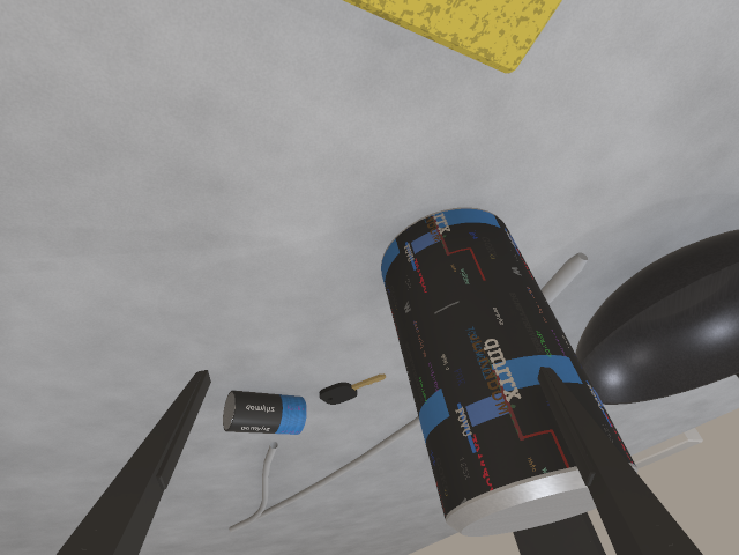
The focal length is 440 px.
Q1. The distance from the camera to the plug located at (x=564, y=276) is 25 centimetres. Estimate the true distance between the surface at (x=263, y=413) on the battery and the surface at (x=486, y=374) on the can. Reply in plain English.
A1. Straight line: 18.4 centimetres.

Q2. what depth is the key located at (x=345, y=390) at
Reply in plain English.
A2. 31.8 centimetres from the camera.

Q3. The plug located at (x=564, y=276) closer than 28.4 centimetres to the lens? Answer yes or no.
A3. Yes.

